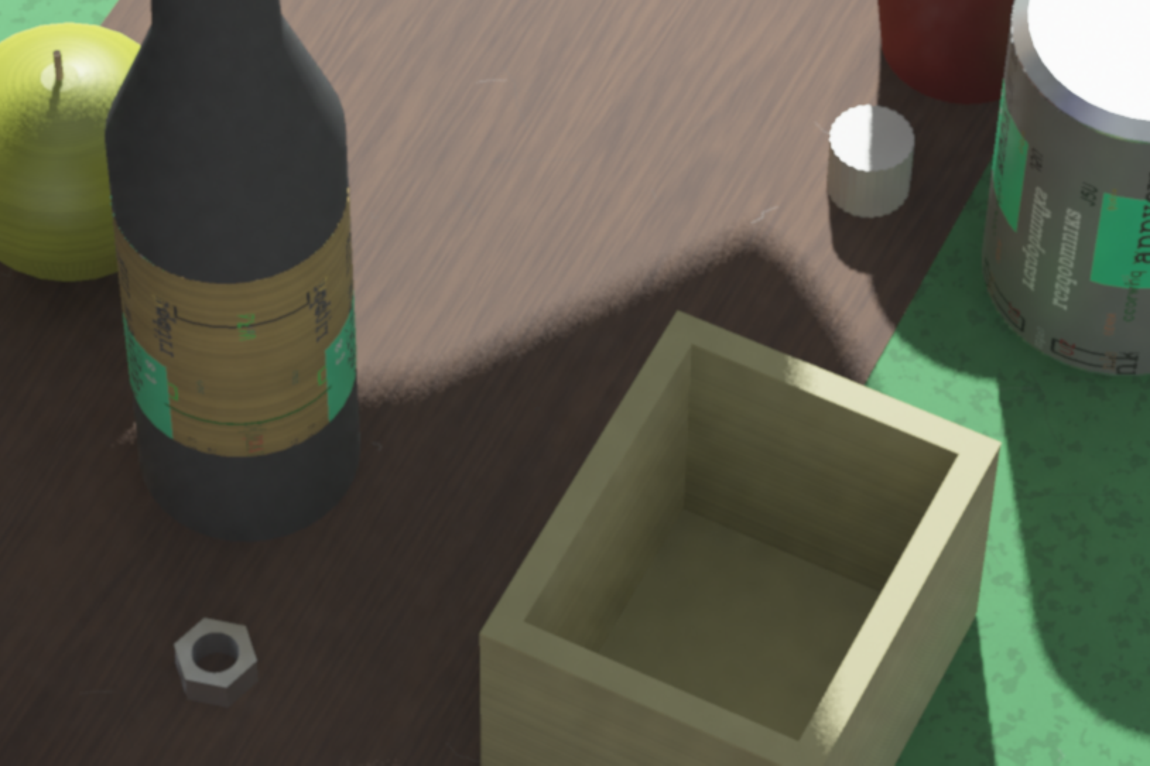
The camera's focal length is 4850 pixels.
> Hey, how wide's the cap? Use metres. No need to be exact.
roughly 0.02 m
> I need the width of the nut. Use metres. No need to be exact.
roughly 0.02 m
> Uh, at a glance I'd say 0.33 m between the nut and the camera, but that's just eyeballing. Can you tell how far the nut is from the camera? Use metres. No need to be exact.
roughly 1.27 m
